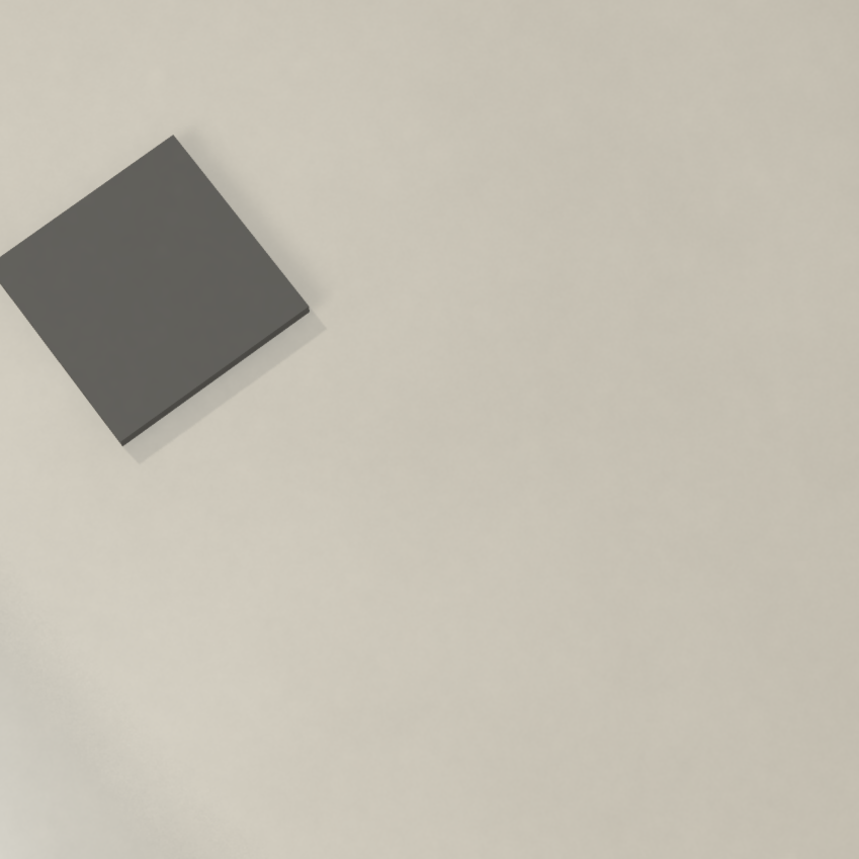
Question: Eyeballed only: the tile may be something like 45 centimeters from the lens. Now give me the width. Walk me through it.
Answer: Distance from the camera ≈ 53.0 cm
Edge pixels: (54, 356), (241, 221)
Span in pixels = √((241 - 54)² + (356 - 221)²) = 231 px
Focal length ≈ 2620 px
Physical span = distance from the camera · span in pixels / focal length = 53.0 · 231 / 2620 = 4.7 cm
